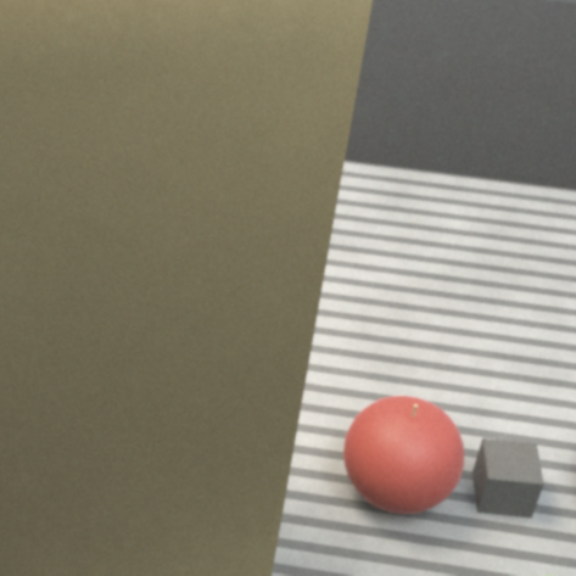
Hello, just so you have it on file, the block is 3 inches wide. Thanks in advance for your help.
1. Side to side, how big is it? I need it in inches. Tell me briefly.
The block measures 3 inches across.
